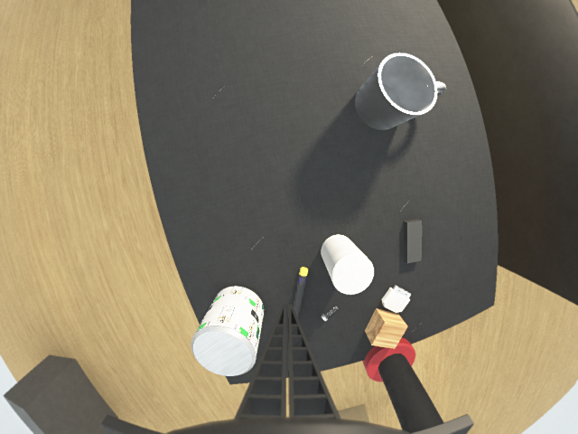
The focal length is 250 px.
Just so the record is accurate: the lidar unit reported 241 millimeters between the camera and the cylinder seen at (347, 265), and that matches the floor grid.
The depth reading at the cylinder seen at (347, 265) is 241 millimeters.
